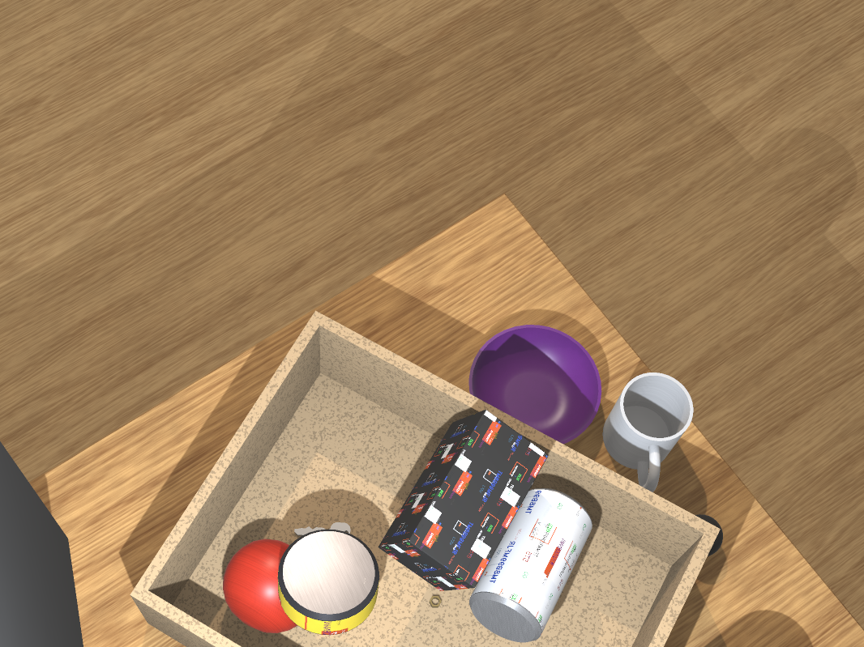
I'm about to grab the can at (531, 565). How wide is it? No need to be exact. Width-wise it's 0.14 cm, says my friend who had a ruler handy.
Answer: 0.14 cm can't be right. It looks like about 6 cm.
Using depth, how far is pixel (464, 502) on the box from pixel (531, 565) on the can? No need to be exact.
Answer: 8 cm
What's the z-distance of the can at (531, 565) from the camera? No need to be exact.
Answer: 112 cm
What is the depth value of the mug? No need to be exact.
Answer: 130 cm
